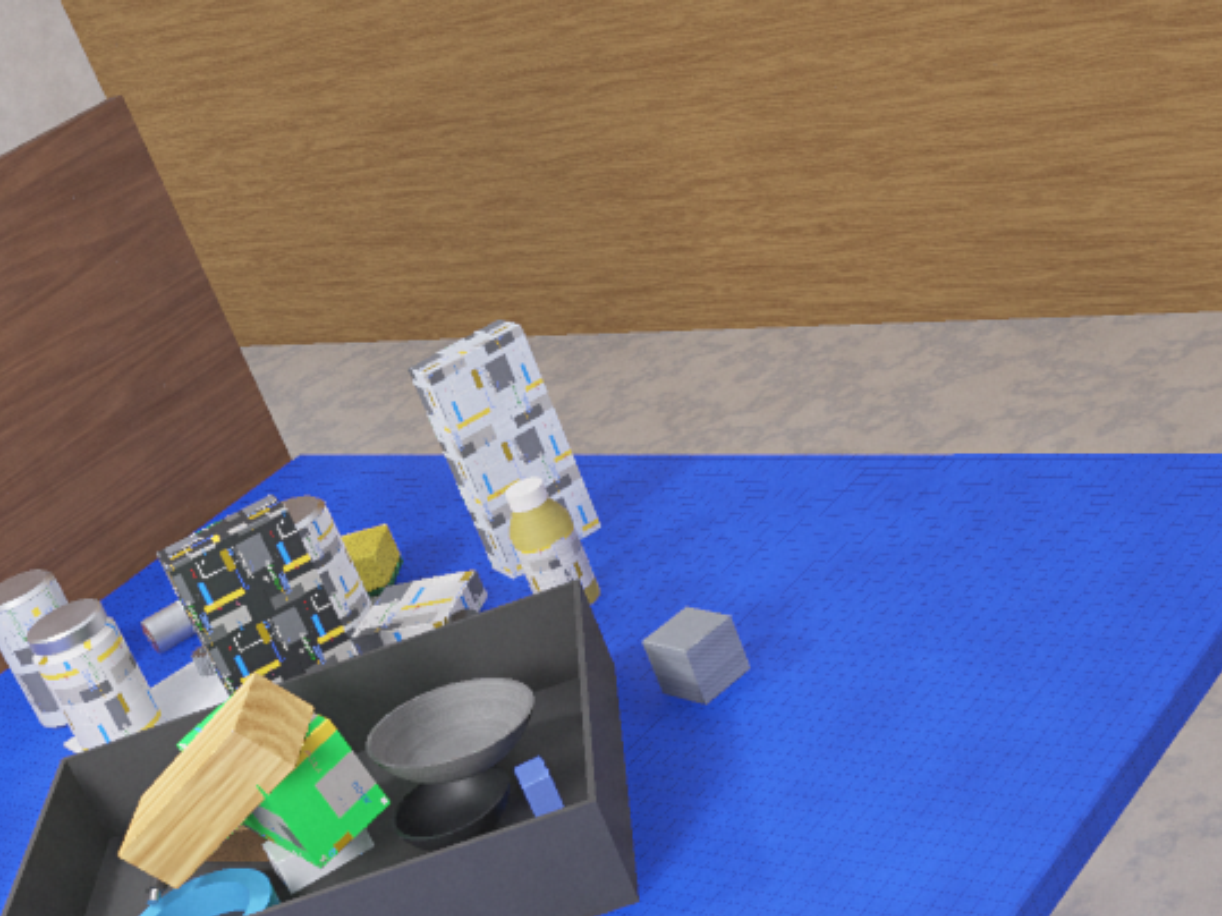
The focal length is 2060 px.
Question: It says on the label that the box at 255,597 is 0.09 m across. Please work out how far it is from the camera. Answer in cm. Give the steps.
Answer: Physical size ≈ 9.0 cm (as stated)
Endpoints: (198, 632), (315, 573)
Apparent size = √((315 - 198)² + (632 - 573)²) = 131 px
Distance from the camera = focal length × physical size / apparent size = 2060 × 9.0 / 131 = 141.5 cm
